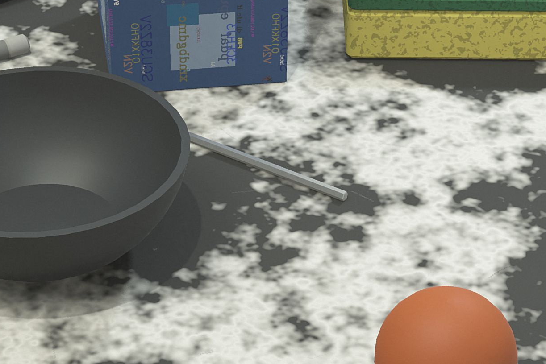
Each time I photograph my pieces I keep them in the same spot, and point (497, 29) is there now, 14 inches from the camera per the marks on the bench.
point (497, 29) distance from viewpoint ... 14 inches
